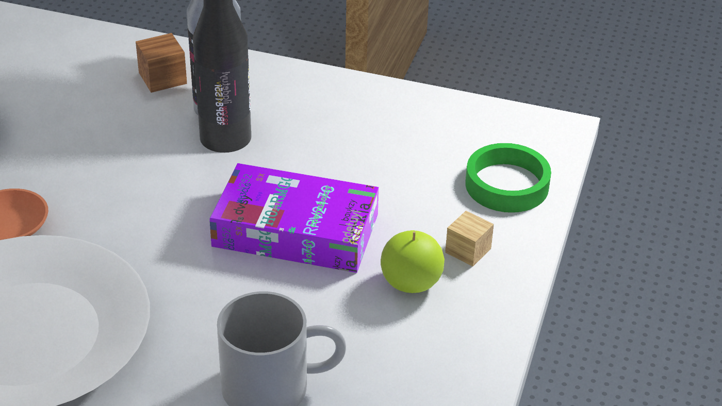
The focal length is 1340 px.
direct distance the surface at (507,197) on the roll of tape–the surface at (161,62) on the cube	0.45 m.
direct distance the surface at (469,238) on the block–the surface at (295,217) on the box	0.18 m.
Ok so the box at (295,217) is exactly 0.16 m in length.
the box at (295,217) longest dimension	0.16 m.
